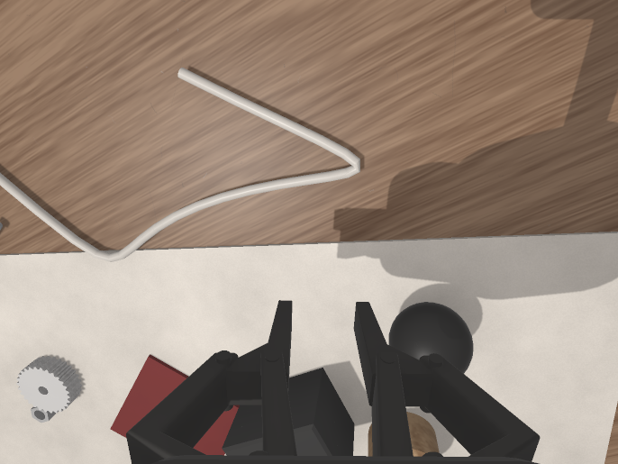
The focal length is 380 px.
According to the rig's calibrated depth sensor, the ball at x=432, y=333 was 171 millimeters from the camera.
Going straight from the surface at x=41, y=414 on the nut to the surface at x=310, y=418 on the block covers 213 millimeters.
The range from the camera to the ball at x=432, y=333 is 171 millimeters.
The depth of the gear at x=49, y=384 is 251 millimeters.
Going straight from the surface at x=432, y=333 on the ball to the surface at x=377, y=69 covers 122 millimeters.
